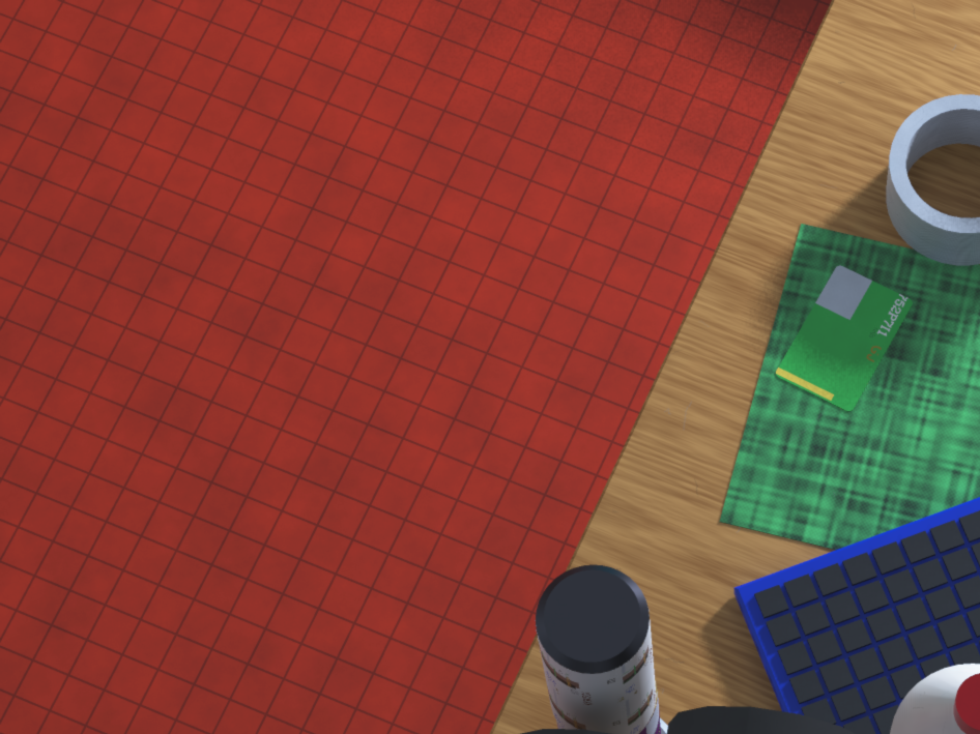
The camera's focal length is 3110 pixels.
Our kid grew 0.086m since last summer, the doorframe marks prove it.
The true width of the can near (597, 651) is 0.05m.
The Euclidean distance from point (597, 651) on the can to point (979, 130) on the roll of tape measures 0.65m.
